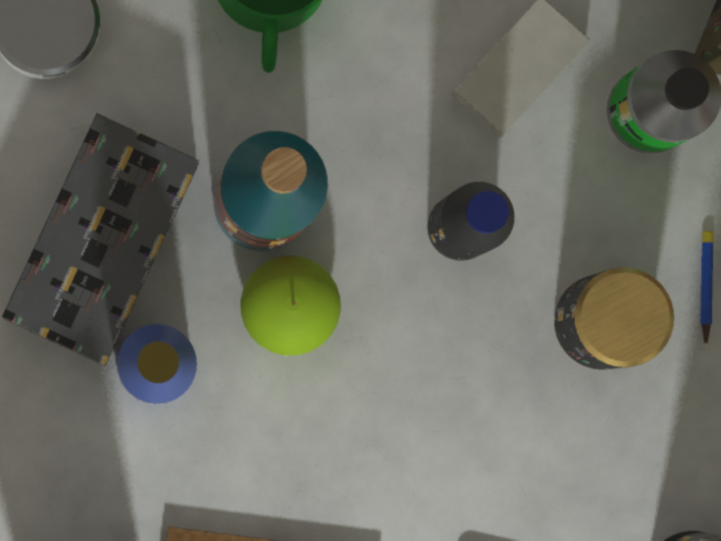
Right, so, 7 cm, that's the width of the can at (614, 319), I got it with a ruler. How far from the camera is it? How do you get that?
Real size = 7.0 cm, as given
Edge pixels: (608, 270), (619, 367)
Apparent size = sqrt((619 - 608)**2 + (367 - 270)**2) = 98 px
Focal length ~ 2920 px
Distance = focal length * real size / apparent size = 2920 * 7.0 / 98 = 208.6 cm
